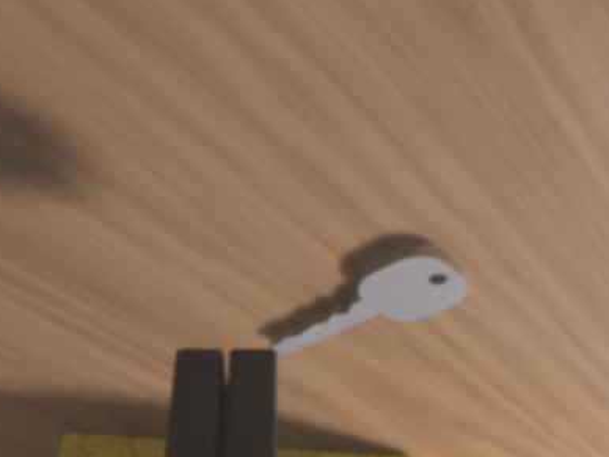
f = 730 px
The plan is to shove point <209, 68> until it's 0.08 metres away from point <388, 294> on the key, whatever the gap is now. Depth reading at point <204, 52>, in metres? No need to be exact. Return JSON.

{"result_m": 0.11}

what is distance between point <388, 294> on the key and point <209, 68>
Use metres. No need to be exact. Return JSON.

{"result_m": 0.07}

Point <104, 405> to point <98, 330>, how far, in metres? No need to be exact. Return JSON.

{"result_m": 0.04}

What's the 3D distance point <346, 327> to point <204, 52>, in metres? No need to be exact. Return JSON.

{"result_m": 0.08}

